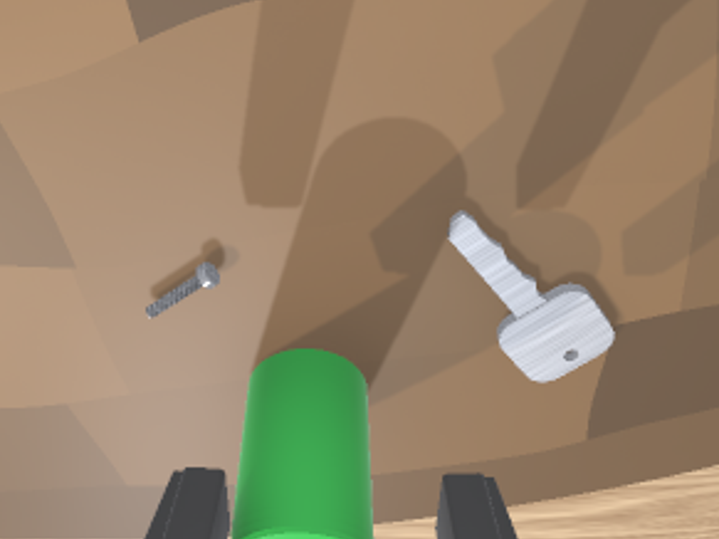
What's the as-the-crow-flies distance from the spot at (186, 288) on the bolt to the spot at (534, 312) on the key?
8 cm

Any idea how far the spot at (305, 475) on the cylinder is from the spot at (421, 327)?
4.7 cm

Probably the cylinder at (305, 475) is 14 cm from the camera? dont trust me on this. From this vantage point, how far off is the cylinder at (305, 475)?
13.4 cm

